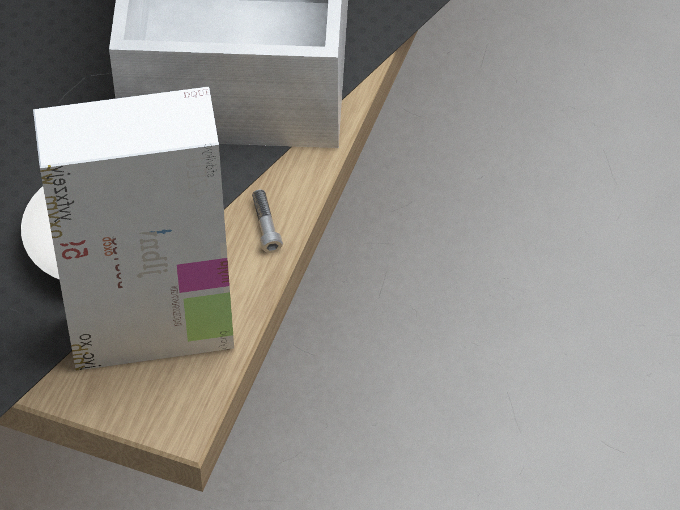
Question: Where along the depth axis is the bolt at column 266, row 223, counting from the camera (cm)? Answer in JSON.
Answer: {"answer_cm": 137}

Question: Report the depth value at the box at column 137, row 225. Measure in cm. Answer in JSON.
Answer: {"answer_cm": 122}

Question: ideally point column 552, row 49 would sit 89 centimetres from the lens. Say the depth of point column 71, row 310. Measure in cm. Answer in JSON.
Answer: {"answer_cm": 127}

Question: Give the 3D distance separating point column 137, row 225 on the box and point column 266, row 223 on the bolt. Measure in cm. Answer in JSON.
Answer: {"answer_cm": 16}

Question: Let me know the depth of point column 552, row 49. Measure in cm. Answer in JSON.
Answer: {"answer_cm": 225}

